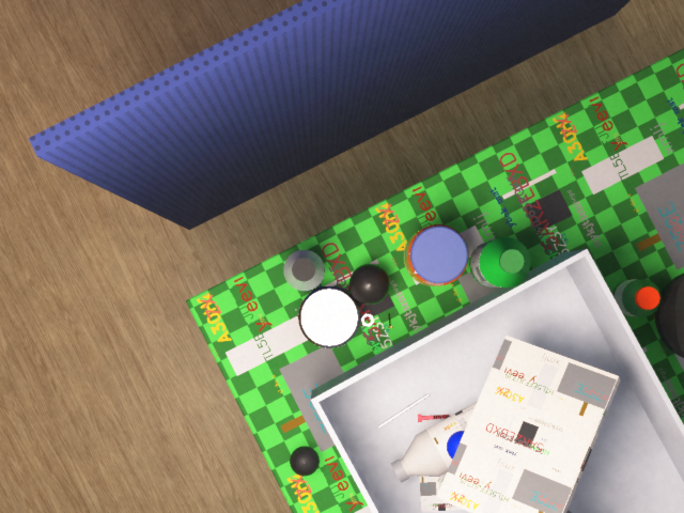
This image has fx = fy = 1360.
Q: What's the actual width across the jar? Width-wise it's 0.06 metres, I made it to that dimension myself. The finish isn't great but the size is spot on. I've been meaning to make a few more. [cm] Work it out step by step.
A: Real span = 6.0 cm (from the question)
There's nothing to calculate: the width is 6.0 cm.
